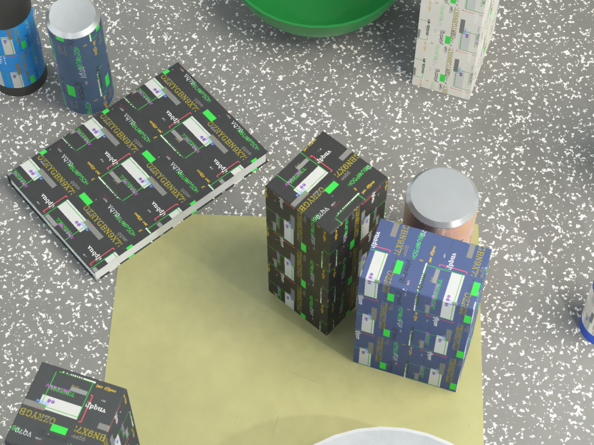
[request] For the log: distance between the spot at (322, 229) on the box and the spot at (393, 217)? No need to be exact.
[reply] Approx. 0.24 m
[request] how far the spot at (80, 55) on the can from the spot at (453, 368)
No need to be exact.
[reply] Approx. 0.47 m
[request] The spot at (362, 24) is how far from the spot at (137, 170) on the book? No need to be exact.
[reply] Approx. 0.28 m
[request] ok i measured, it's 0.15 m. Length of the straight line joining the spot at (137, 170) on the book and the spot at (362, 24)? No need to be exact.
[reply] 0.15 m
